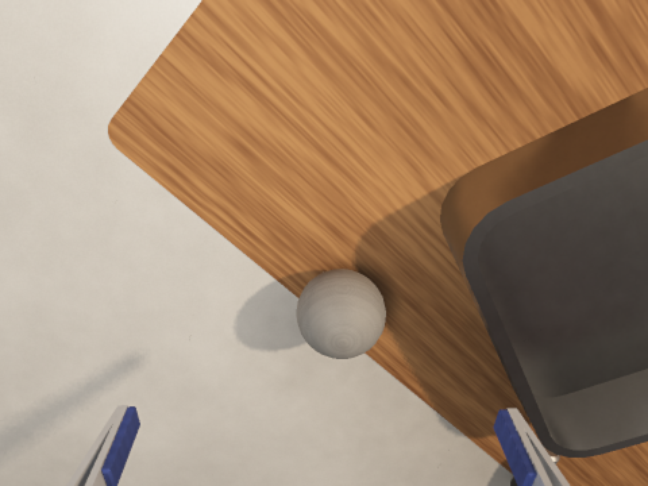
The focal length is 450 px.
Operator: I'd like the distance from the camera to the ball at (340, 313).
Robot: Close to 0.194 metres.
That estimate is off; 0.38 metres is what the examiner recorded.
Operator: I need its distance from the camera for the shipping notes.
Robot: Using the given value, 0.38 metres.
